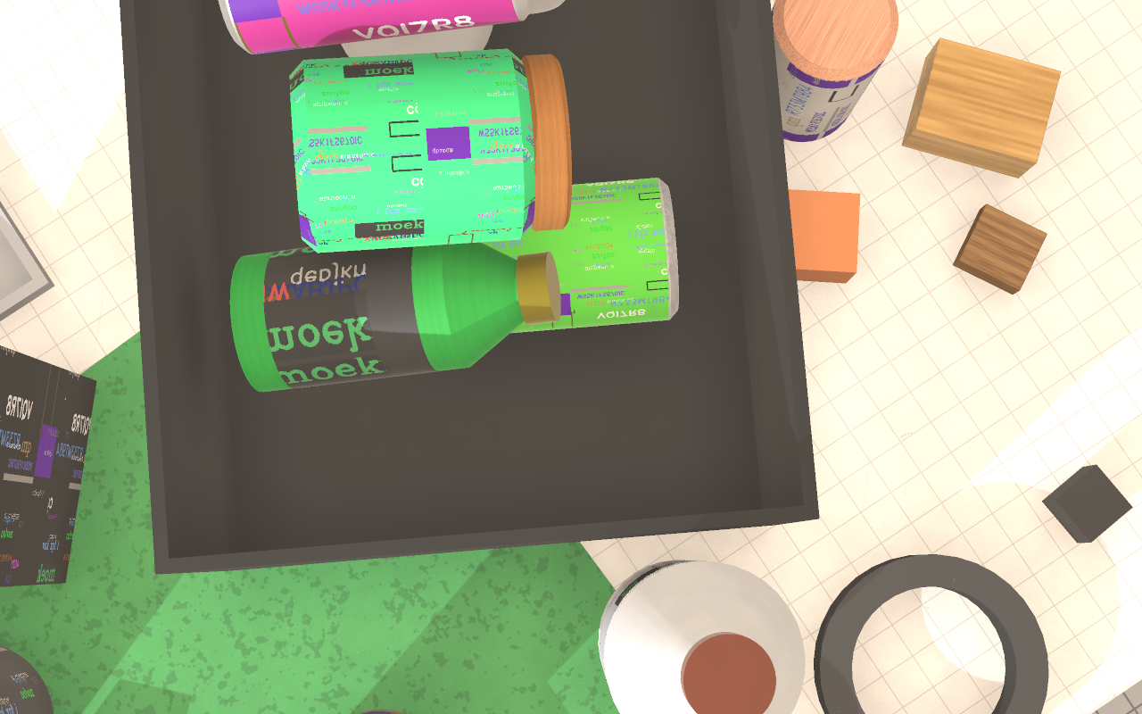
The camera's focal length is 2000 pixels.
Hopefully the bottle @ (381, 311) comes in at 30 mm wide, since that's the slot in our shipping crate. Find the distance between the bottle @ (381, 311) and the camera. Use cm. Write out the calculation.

Real size ≈ 5.4 cm
Edges: (388, 248), (403, 375)
Size in the image = √((403 − 388)² + (375 − 248)²) = 128 px
Distance = focal length × real size / size in the image = 2000 × 5.4 / 128 = 84.4 cm
